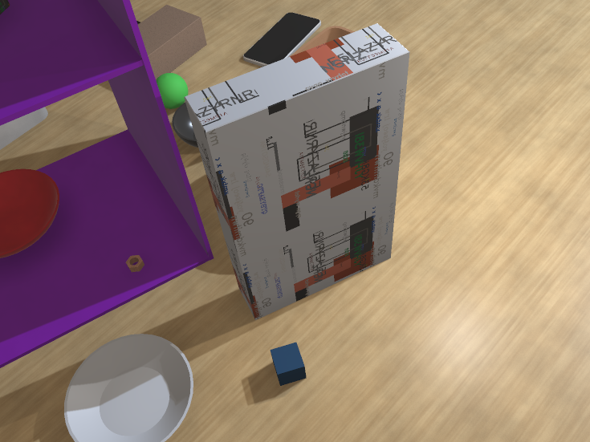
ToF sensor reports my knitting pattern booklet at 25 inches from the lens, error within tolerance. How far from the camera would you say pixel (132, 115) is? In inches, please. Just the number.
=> 30.2
